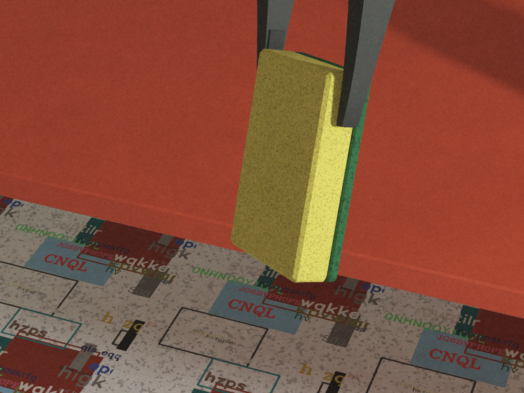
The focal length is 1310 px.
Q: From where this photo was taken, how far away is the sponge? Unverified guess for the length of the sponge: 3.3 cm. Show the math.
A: Real size ≈ 11.7 cm
Endpoints: (279, 272), (317, 57)
Size in pixels = √((317 - 279)² + (272 - 57)²) = 218 px
Distance = focal length × real size / size in pixels = 1310 × 11.7 / 218 = 70.3 cm
